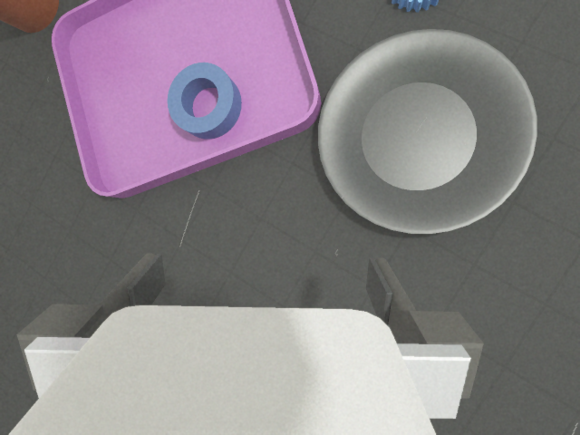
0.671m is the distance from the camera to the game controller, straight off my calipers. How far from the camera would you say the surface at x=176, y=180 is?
0.293m
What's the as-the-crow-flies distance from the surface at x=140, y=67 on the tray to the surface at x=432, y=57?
0.246m
